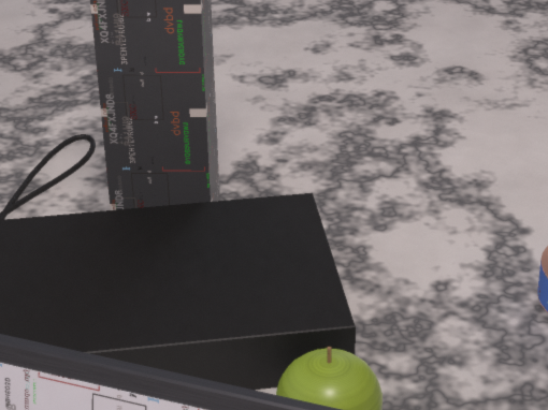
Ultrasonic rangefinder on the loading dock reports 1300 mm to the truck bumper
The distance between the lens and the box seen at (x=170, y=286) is 880 mm.
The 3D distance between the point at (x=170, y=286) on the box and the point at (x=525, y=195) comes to 318 mm.
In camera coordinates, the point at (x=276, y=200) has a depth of 970 mm.
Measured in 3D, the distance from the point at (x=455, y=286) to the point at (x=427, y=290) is 20 mm.
